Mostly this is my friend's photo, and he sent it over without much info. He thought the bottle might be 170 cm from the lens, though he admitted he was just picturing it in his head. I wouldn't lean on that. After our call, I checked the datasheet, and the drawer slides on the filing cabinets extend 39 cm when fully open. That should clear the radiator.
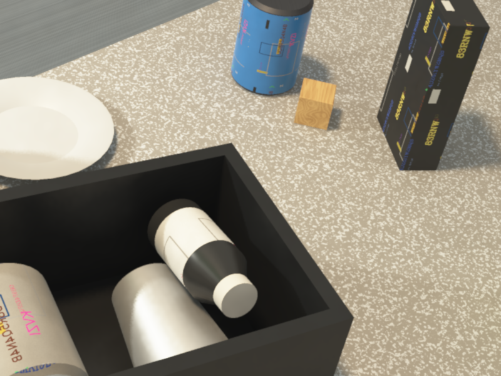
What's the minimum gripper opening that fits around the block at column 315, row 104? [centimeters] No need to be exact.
Roughly 4 cm
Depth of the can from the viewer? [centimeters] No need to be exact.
Roughly 103 cm
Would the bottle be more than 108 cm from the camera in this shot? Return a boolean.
False
